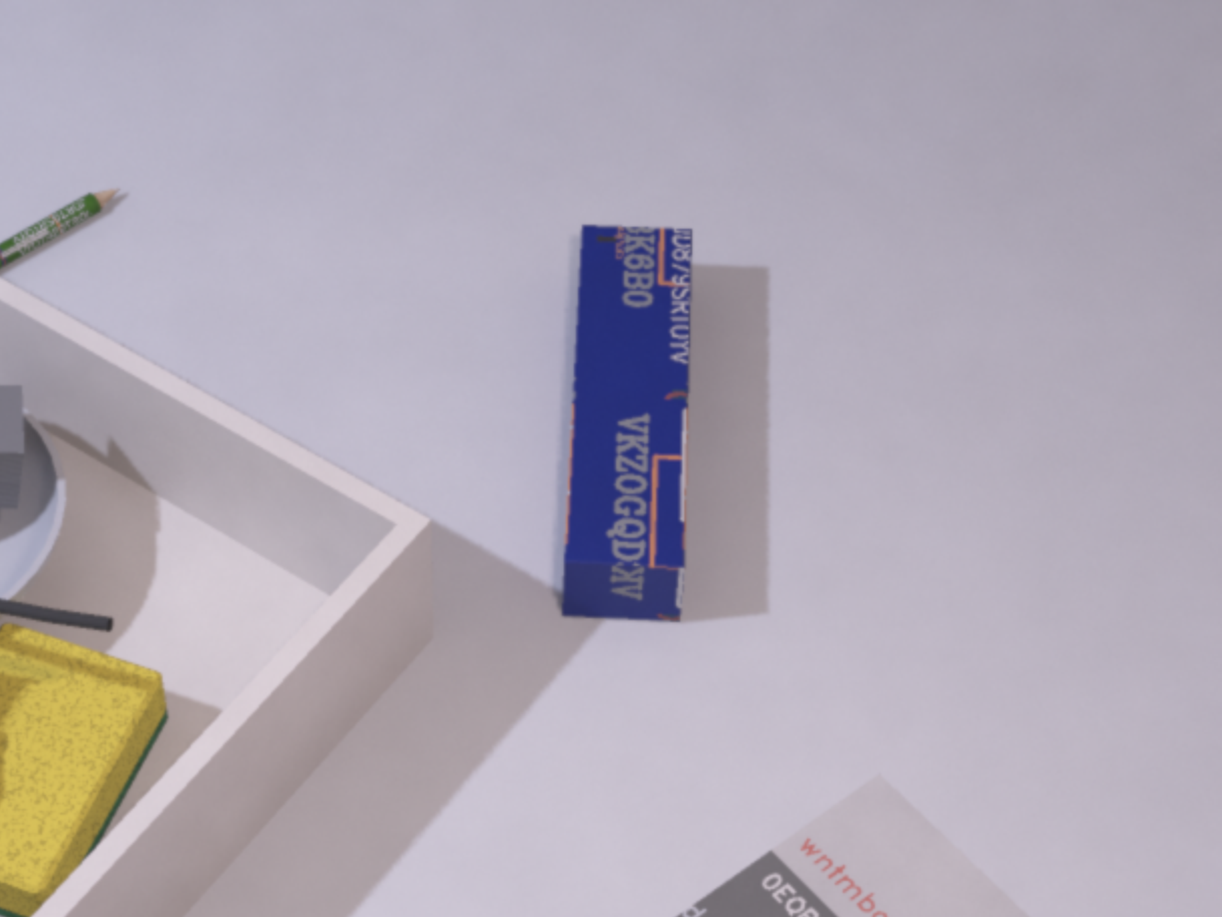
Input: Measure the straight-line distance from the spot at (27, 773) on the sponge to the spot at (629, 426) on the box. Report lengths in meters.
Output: 0.281 meters
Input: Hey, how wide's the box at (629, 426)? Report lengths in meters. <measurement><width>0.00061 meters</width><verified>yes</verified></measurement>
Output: It looks closer to 0.046 meters, so I'd double-check that 0.00061 meters.
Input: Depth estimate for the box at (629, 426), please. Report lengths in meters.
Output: 1.188 meters
